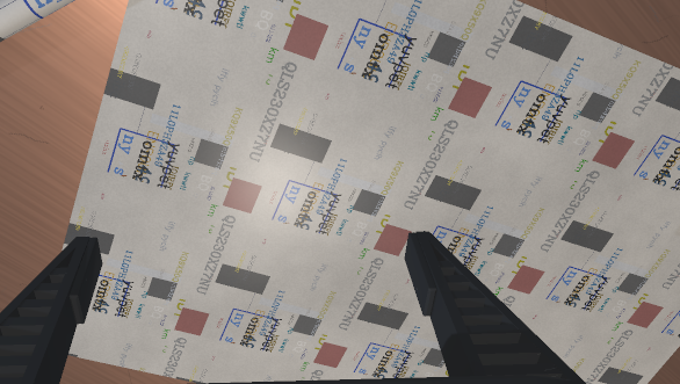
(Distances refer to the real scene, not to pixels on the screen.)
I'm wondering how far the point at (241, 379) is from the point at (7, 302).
11.2 centimetres
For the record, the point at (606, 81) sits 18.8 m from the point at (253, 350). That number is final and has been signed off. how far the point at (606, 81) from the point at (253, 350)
18.8 m can't be right. It looks like about 18.8 centimetres.
